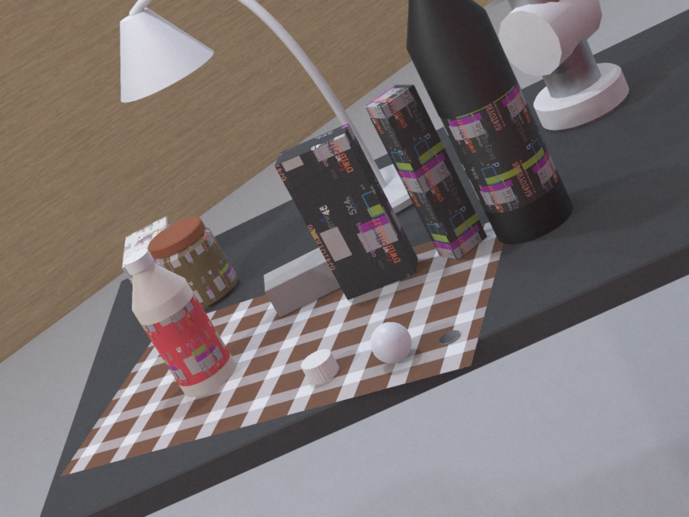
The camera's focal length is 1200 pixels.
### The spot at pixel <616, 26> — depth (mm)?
Somewhere near 4596mm.

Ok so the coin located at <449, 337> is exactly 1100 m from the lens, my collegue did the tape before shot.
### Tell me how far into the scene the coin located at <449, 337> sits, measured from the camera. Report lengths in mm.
That 1100 m doesn't fit this picture. I'd estimate 1148mm.

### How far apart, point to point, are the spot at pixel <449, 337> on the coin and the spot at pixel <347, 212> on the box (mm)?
Looks like 212mm.

